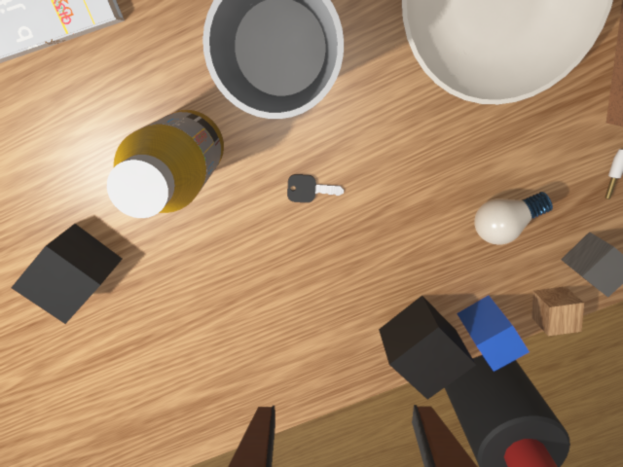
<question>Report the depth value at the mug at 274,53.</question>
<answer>roughly 31 cm</answer>
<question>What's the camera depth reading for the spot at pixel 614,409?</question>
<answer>roughly 136 cm</answer>
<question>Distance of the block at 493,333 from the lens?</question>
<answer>roughly 36 cm</answer>
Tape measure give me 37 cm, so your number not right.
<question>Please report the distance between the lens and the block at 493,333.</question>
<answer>37 cm</answer>
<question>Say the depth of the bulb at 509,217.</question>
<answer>roughly 35 cm</answer>
